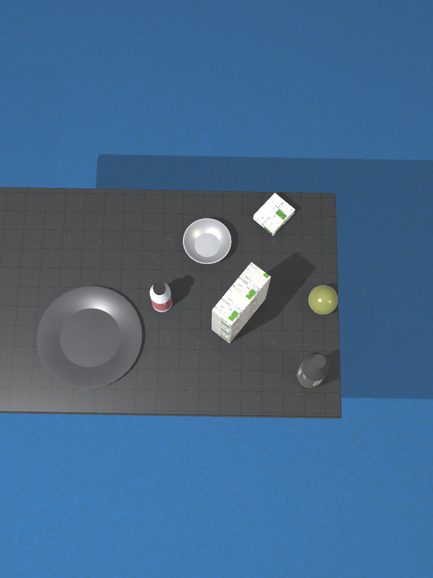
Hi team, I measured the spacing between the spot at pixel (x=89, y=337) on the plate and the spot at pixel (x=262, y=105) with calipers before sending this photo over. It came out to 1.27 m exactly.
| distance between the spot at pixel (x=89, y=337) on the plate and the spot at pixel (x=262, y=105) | 1.27 m |
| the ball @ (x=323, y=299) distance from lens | 1.57 m |
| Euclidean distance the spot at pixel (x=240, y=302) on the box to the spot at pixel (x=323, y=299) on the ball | 0.19 m |
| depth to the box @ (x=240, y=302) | 1.47 m |
